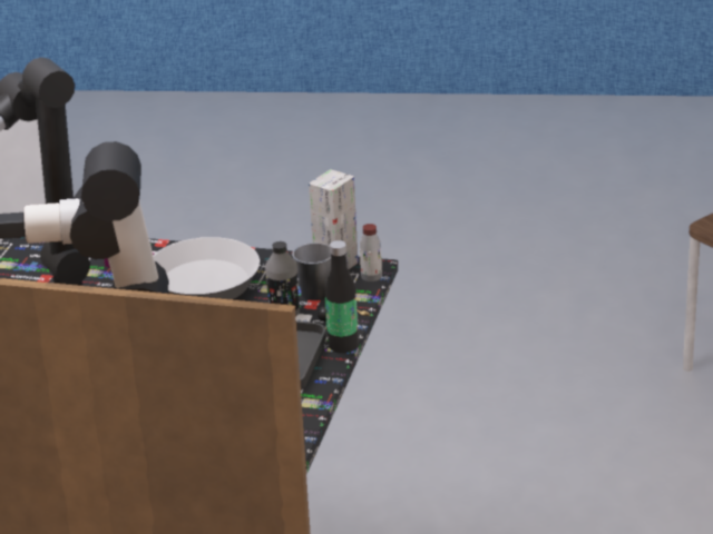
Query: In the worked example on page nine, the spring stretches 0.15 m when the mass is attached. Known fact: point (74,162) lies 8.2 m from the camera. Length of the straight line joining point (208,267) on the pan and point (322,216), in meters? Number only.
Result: 0.36
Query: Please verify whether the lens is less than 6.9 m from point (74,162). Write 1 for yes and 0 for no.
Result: 0
